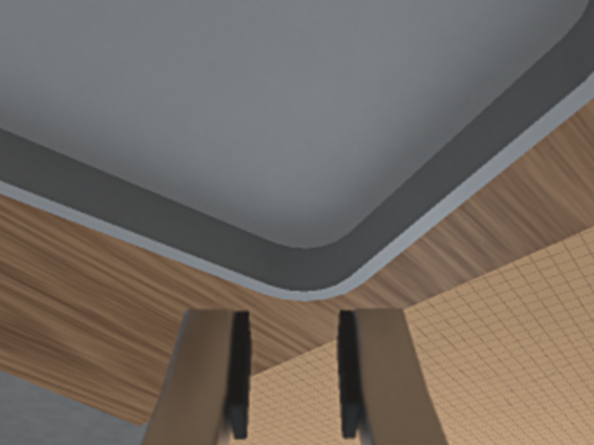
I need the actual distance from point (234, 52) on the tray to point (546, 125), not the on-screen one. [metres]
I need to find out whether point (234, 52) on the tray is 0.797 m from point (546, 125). 0.11
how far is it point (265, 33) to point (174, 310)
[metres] 0.19
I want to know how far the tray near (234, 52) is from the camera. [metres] 0.222
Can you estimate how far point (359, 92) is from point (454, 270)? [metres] 0.125
